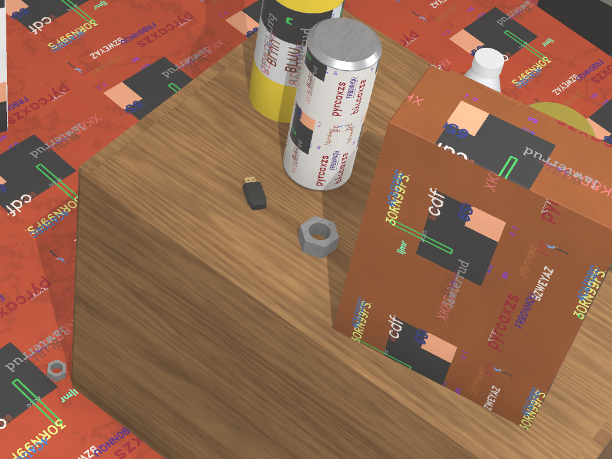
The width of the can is 52 mm.
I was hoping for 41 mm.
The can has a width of 52 mm.
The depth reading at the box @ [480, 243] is 878 mm.
